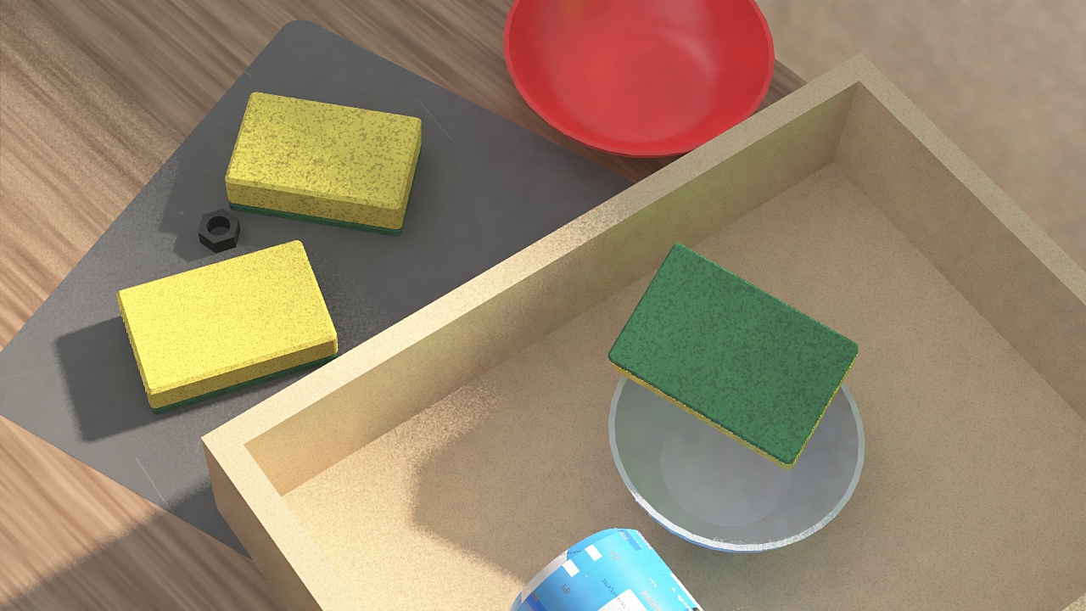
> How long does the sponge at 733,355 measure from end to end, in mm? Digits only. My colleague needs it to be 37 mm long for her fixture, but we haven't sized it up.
100
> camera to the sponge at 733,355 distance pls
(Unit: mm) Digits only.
837
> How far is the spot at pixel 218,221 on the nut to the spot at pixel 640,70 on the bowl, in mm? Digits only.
254
